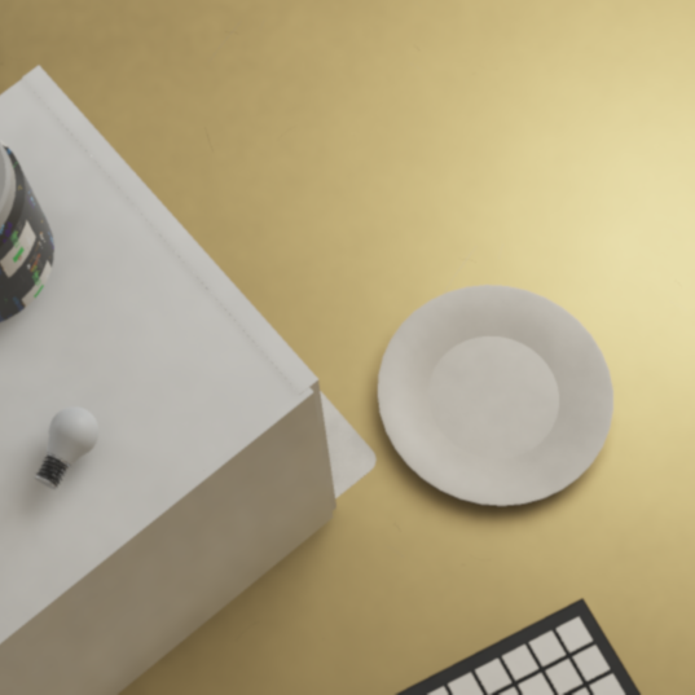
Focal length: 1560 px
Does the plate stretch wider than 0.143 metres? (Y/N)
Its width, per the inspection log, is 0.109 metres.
N

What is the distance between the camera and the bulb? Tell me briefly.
0.563 metres from the camera.

